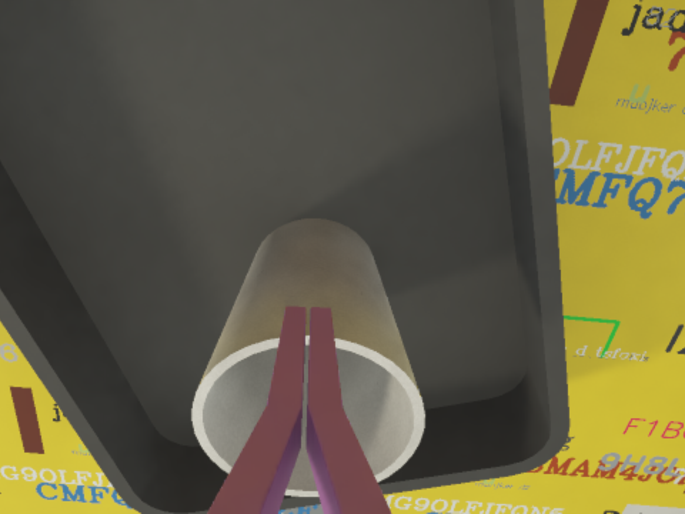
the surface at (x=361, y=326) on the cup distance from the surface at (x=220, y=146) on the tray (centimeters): 8.4
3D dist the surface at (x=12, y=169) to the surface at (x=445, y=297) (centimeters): 16.6
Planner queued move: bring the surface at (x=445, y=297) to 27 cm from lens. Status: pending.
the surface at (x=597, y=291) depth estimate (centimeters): 25.9
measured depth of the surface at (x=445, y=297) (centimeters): 25.6
